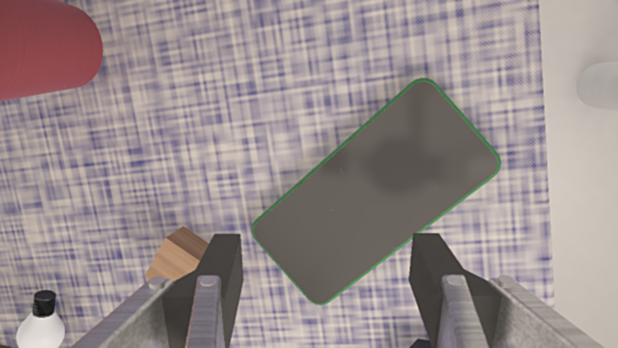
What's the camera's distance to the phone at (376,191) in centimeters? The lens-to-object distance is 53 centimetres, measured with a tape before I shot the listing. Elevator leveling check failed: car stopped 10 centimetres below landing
53
